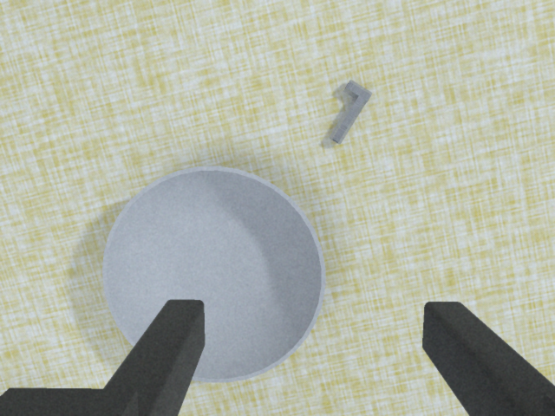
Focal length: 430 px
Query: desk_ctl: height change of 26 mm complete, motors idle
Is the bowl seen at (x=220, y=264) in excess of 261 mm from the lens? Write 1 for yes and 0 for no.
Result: 1
